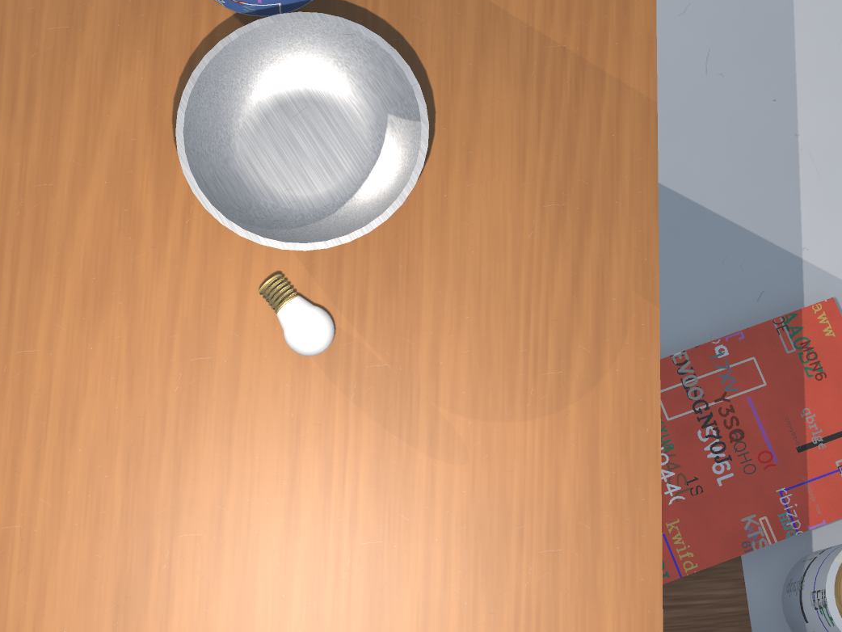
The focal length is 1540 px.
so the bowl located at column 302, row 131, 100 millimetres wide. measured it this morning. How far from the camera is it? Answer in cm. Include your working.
Physical size = 10.0 cm (given)
Opposite edges: (175, 131), (428, 131)
Size in the image = 428 − 175 = 253 px
Distance from the camera = focal length × physical size ÷ size in the image = 1540 × 10.0 ÷ 253 = 60.9 cm
